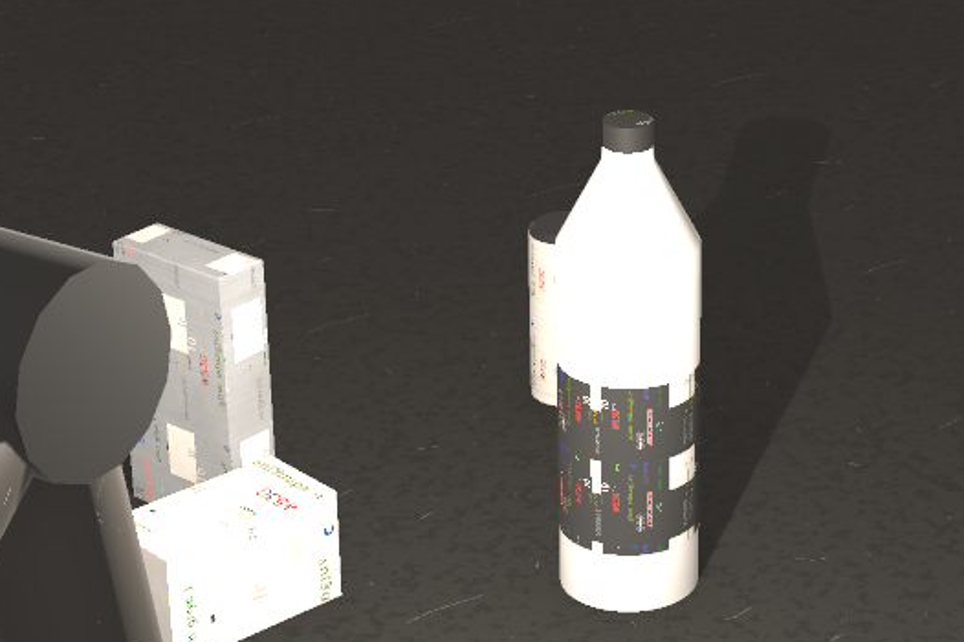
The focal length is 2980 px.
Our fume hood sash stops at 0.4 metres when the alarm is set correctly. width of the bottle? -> 0.09 metres.
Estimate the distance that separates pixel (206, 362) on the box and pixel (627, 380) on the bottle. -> 0.29 metres.
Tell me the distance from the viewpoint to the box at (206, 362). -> 1.89 metres.
